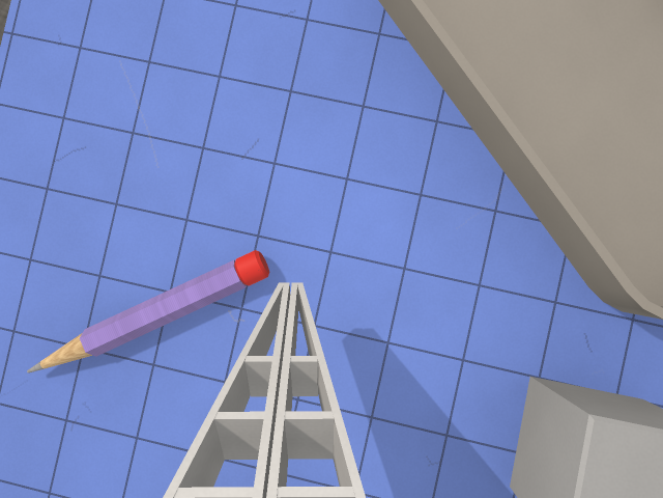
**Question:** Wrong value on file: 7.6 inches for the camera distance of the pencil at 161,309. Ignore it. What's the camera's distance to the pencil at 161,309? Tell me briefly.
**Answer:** The pencil at 161,309 sits 5.6 inches from the camera.

